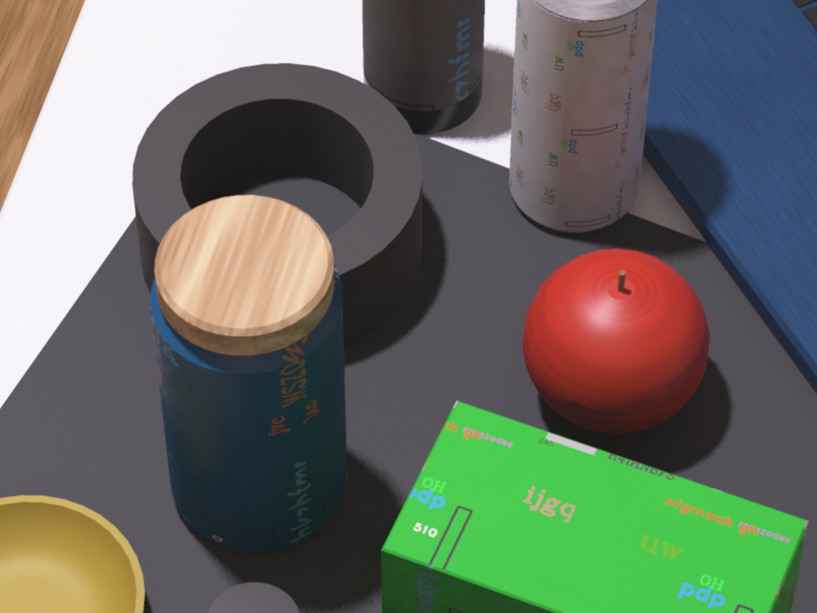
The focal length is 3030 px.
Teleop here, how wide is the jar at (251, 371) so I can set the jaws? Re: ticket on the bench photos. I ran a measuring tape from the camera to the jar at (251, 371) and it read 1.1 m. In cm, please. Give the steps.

Depth ~ 110.0 cm (given)
Edges: (159, 375), (344, 369)
Size in pixels = sqrt((344 - 159)**2 + (375 - 369)**2) = 185 px
Physical size = depth * size in pixels / focal length = 110.0 * 185 / 3030 = 6.7 cm
